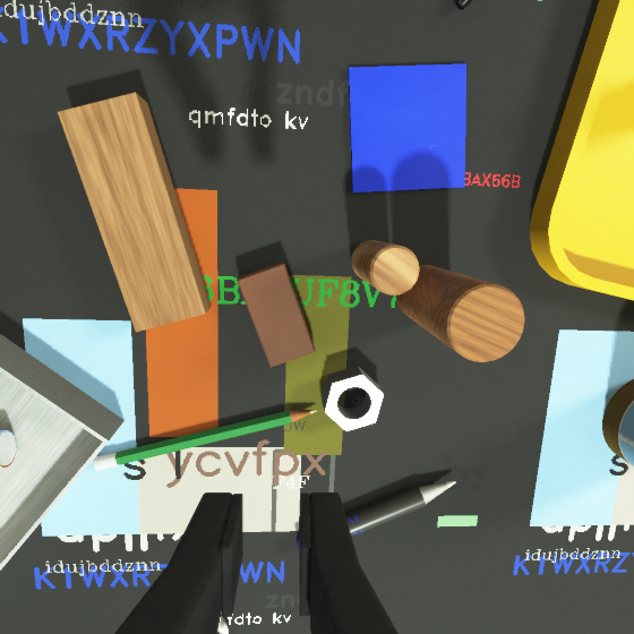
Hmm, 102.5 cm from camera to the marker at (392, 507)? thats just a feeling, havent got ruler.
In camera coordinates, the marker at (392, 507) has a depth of 29.3 cm.
